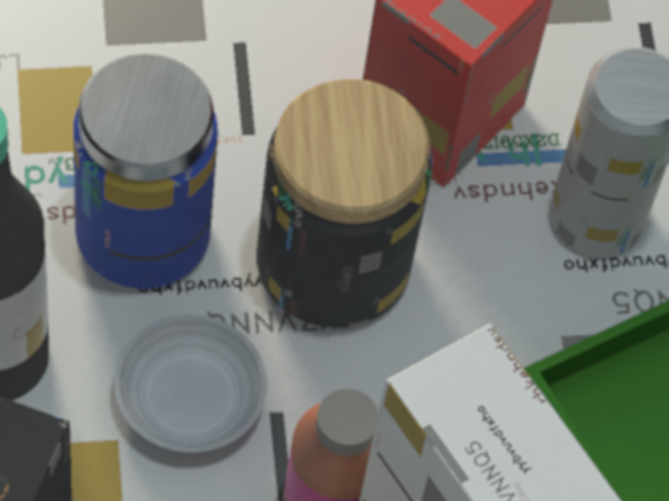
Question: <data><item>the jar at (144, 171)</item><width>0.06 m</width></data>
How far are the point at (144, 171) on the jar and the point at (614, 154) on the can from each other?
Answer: around 0.2 m

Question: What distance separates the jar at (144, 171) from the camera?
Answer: around 1.1 m

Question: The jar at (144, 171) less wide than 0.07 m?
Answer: yes

